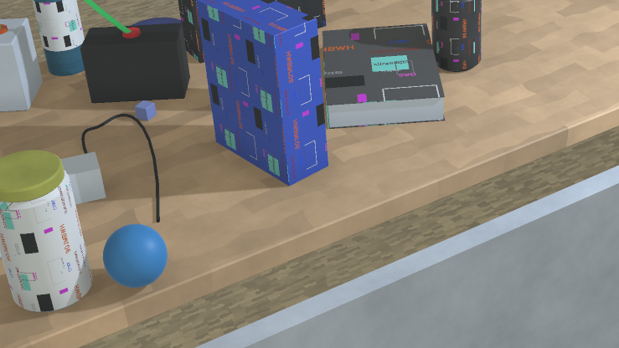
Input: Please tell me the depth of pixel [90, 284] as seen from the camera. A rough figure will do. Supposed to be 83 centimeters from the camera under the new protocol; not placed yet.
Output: 115 centimeters from the camera.
